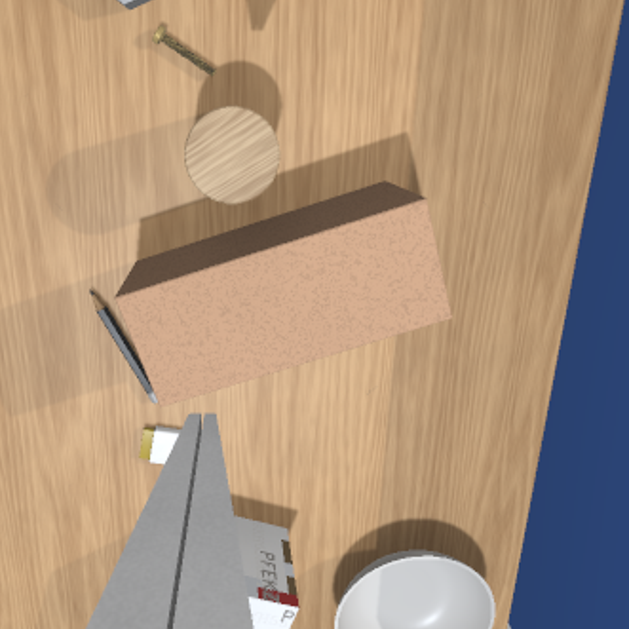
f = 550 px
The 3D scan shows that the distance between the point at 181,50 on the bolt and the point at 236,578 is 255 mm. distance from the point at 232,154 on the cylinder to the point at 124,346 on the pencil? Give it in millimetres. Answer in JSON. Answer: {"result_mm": 133}
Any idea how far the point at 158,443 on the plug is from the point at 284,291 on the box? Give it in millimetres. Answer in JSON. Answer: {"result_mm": 144}
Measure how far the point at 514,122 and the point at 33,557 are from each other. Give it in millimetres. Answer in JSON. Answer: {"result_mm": 390}
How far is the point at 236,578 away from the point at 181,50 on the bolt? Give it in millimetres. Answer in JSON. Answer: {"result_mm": 255}
